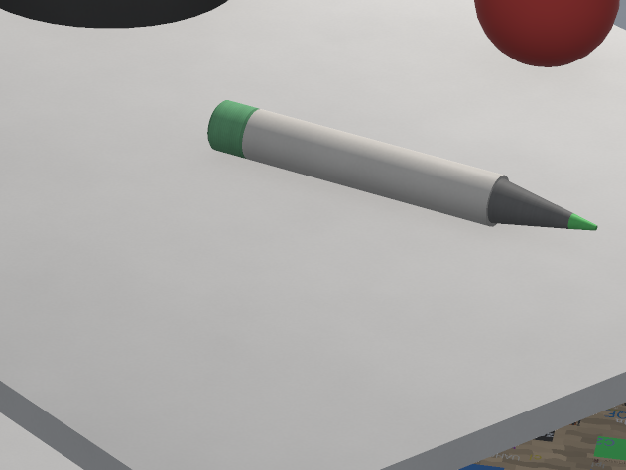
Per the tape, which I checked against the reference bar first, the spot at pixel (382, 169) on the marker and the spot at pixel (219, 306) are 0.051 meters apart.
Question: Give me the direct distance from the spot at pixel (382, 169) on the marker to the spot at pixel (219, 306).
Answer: From what you told me, 0.051 meters.

